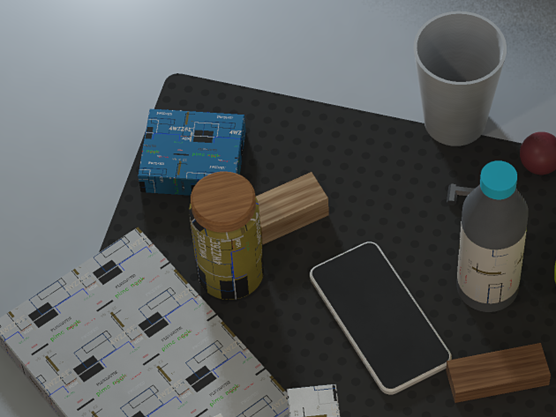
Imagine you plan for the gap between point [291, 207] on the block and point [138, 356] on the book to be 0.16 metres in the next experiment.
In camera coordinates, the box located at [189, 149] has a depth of 1.85 metres.
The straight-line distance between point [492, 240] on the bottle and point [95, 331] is 0.36 metres.
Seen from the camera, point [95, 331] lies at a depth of 1.75 metres.
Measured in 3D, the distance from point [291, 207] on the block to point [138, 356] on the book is 0.2 metres.
